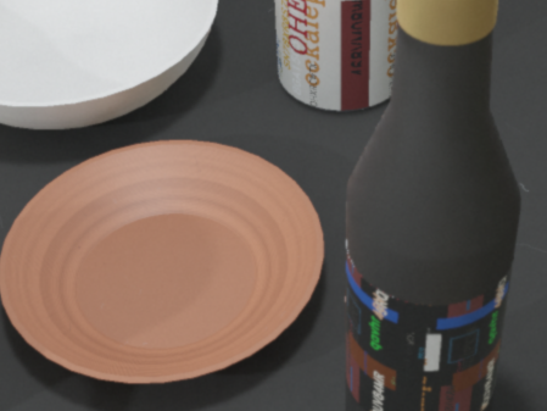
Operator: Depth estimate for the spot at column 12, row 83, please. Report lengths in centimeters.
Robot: Depth: 65.9 centimeters.
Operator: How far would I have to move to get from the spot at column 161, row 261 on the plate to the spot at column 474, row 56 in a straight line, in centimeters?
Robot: Somewhere around 26 centimeters.
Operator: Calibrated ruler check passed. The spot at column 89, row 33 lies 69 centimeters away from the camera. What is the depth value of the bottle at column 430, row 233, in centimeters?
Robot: It's 36.9 centimeters away.
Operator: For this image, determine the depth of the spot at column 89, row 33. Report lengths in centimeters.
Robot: It's 69 centimeters, as stated.
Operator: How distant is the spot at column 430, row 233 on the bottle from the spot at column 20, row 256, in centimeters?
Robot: I get 24.2 centimeters.
